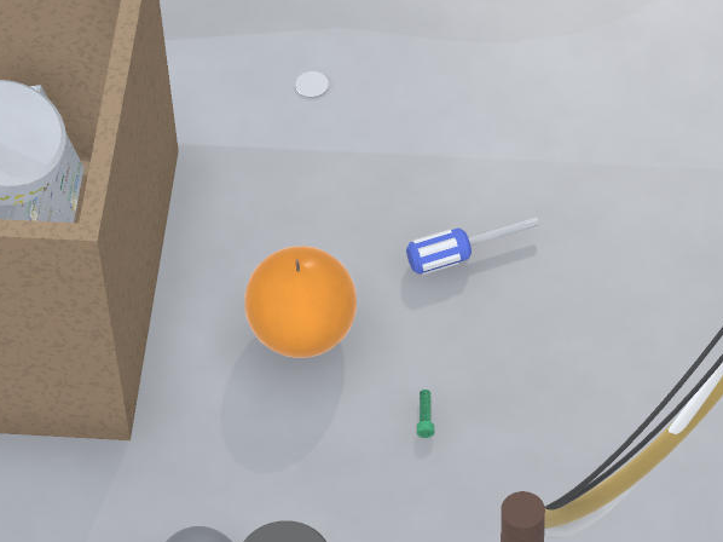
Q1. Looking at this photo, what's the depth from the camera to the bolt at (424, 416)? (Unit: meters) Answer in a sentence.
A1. The camera is 2.05 metres from the bolt at (424, 416).

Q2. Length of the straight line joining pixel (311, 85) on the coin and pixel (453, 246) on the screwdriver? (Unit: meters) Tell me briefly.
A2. 0.2 metres or so.

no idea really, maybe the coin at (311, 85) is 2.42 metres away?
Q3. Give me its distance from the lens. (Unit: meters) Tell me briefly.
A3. Roughly 2.25 metres.

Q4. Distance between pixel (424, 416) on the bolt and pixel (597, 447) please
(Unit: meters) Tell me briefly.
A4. approx 0.12 metres

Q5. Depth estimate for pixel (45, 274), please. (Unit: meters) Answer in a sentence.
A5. I'd say 1.91 metres.

